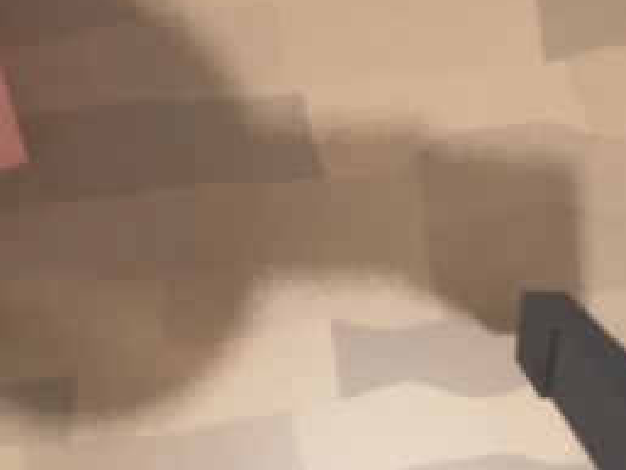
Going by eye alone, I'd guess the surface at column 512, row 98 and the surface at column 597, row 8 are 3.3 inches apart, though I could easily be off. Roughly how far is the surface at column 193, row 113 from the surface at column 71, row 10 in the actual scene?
Looks like 1.1 inches.
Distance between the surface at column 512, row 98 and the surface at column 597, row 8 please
It's about 0.9 inches.
